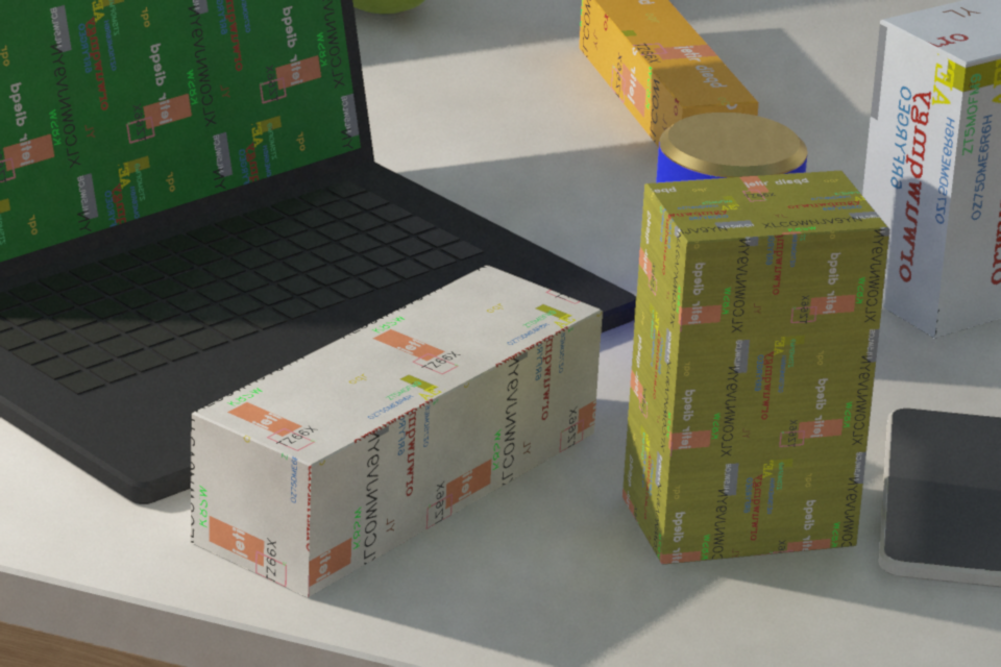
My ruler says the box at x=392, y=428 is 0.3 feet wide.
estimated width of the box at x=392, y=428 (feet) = 0.3
